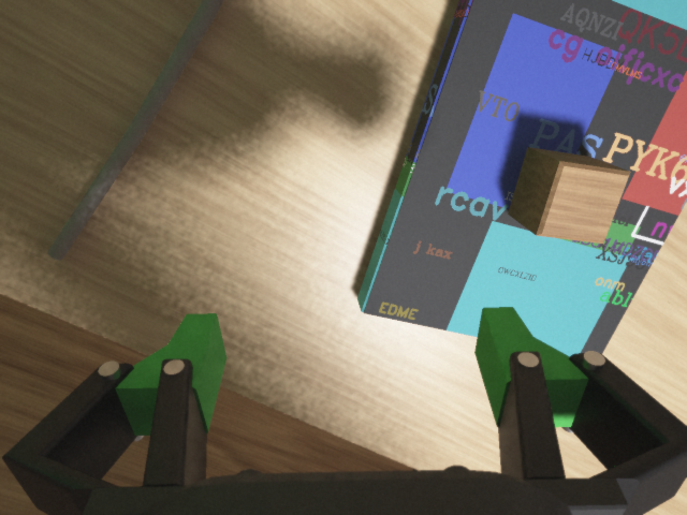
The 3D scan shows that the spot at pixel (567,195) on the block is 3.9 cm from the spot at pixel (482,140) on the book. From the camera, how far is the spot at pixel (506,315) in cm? 13.5
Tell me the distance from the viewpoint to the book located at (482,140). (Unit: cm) 20.2
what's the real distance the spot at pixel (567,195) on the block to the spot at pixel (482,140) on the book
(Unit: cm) 3.9
